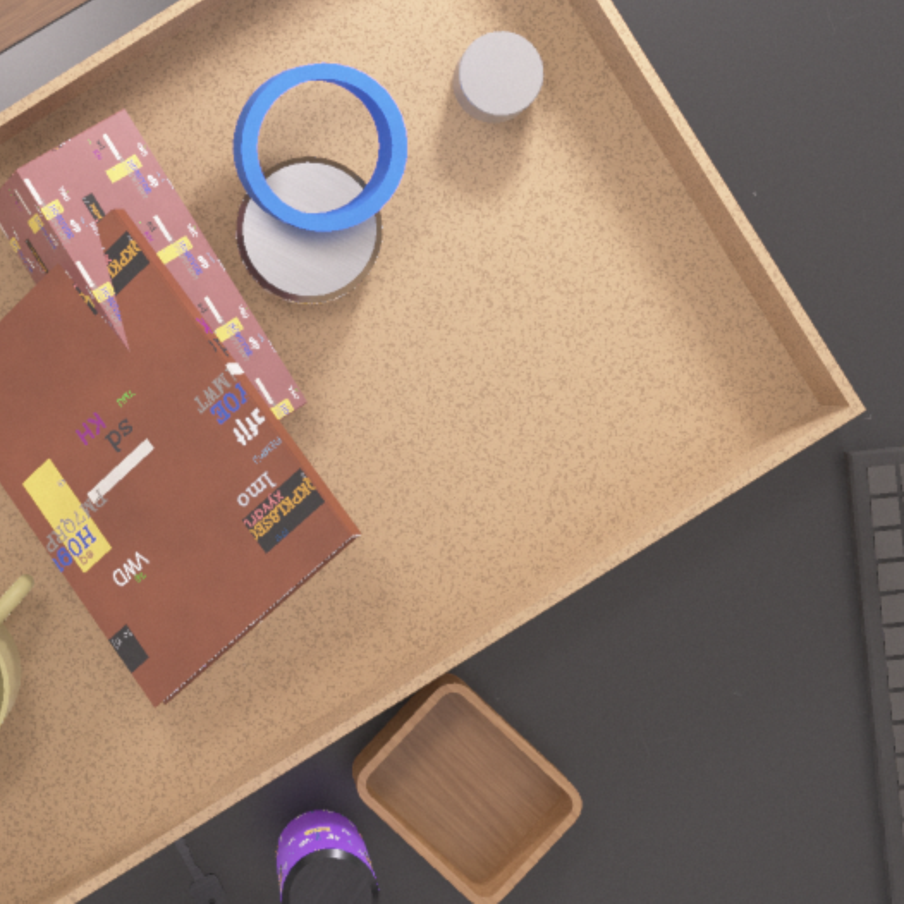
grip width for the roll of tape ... 0.1 meters.
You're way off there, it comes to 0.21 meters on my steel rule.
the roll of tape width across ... 0.21 meters.
